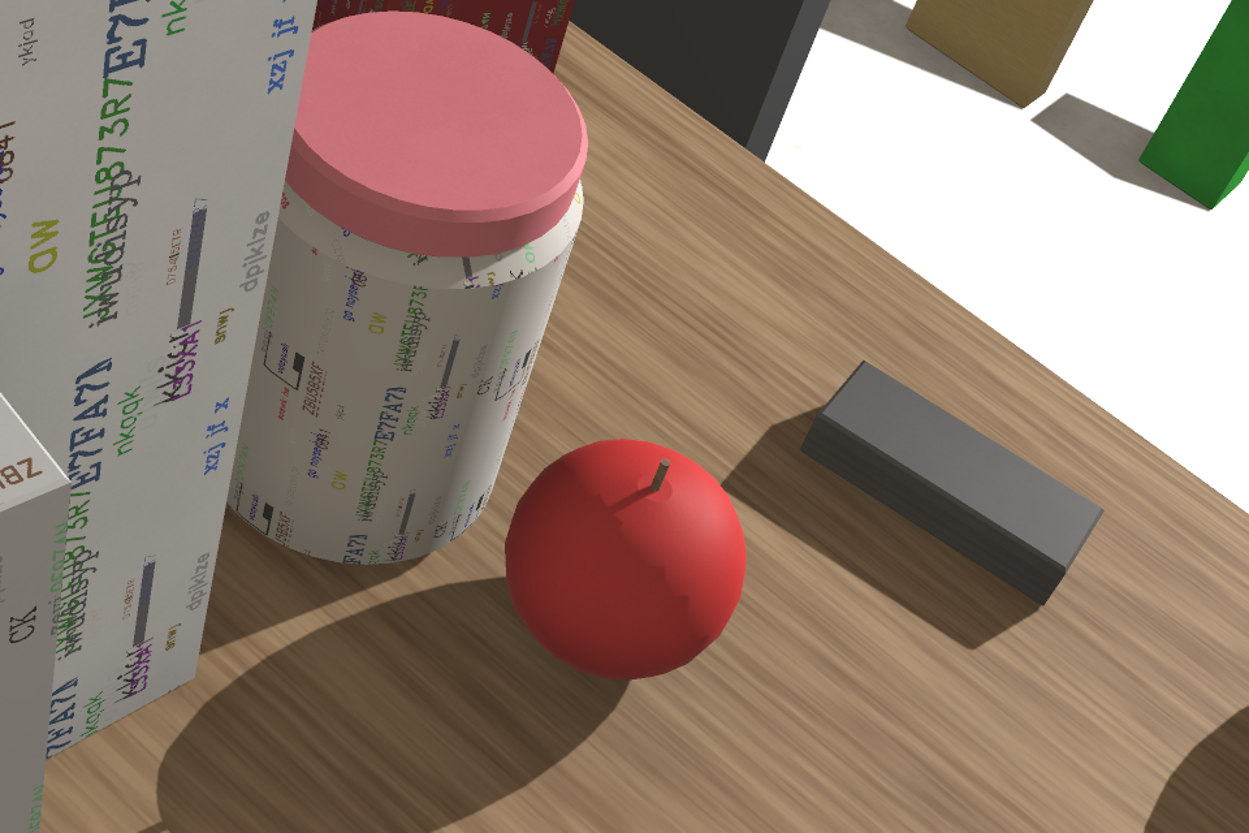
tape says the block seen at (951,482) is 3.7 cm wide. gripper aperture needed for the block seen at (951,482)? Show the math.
Physical size = 3.7 cm (as stated)
There's nothing to calculate: the width is 3.7 cm.
